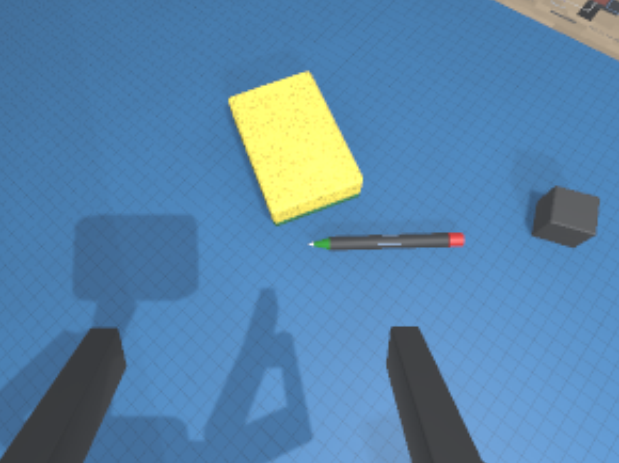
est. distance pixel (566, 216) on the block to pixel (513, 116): 103 millimetres
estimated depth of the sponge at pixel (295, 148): 316 millimetres
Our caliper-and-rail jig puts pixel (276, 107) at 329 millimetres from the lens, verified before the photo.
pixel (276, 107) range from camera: 329 millimetres
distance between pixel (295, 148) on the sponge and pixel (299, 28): 148 millimetres
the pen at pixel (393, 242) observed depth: 309 millimetres
